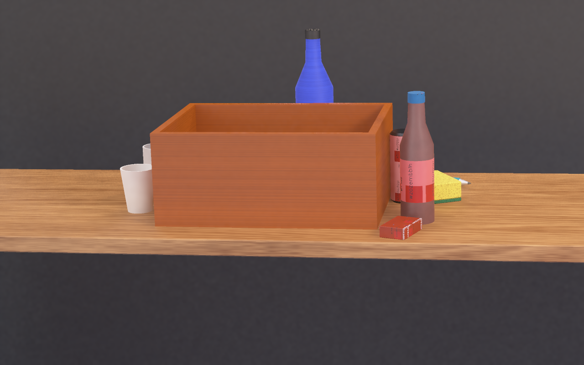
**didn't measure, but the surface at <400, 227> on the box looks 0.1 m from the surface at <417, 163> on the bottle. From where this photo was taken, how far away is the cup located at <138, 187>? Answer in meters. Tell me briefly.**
2.58 m from the camera.

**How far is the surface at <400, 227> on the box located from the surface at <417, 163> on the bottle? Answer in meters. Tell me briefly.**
0.13 m

